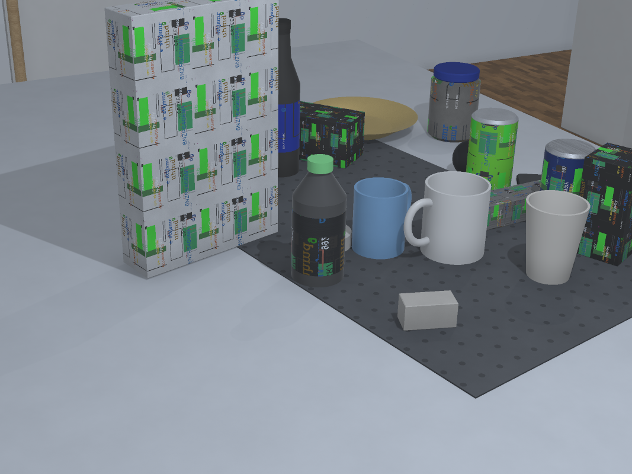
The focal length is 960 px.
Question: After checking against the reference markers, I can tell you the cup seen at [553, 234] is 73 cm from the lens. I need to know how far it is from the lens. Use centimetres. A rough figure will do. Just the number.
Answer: 73

